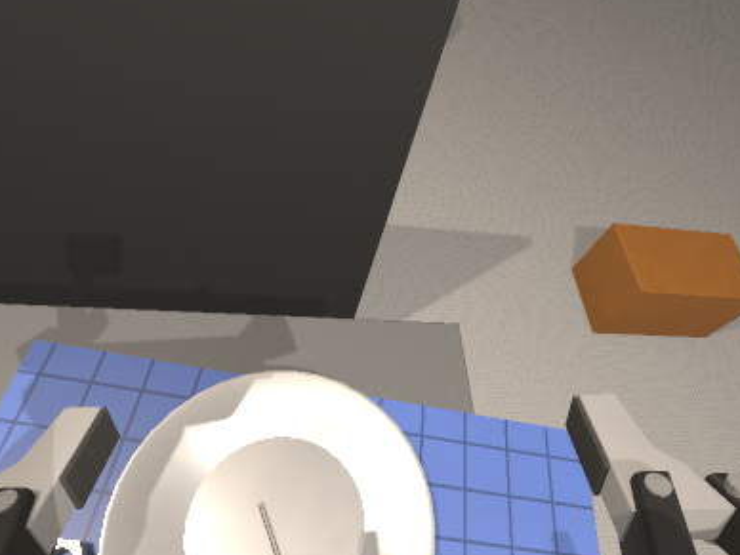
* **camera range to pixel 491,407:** 130.4 cm
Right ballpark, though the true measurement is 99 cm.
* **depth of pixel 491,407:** 99 cm
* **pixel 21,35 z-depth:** 43.4 cm
